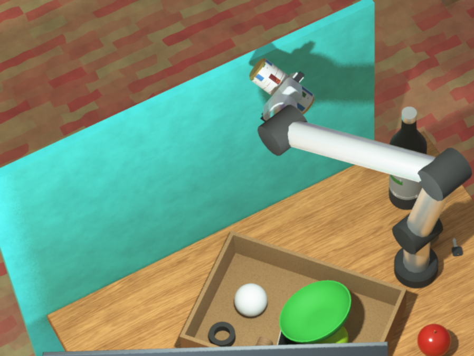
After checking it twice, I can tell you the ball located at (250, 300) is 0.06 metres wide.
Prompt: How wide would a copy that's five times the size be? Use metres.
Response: 0.3

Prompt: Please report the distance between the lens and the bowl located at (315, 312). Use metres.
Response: 3.38

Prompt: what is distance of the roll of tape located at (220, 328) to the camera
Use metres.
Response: 3.42

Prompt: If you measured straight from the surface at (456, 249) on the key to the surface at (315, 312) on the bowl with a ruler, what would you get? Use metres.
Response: 0.31

